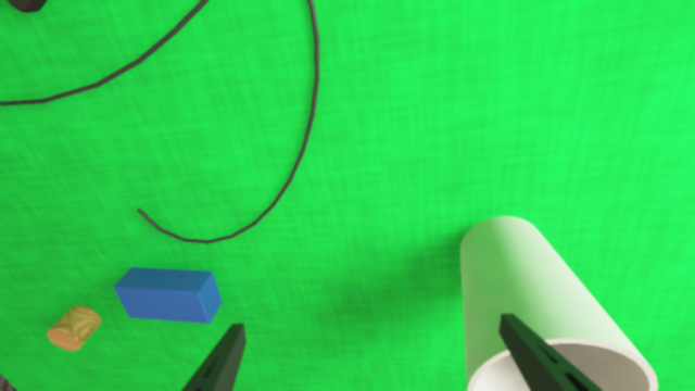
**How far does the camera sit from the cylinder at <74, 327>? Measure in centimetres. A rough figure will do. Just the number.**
34

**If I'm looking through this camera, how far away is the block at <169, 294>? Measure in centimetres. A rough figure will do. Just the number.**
29

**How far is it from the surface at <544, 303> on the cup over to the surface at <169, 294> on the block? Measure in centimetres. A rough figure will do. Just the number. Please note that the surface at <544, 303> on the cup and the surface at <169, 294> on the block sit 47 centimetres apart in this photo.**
47

